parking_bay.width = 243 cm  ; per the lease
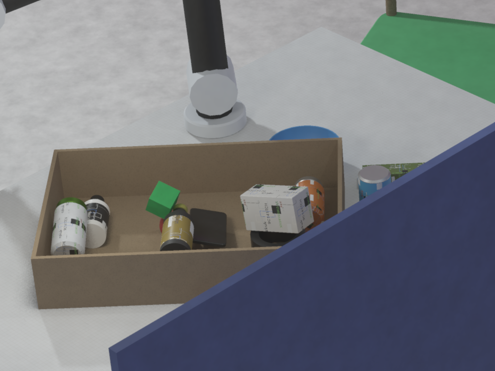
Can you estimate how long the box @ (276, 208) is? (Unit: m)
about 0.14 m

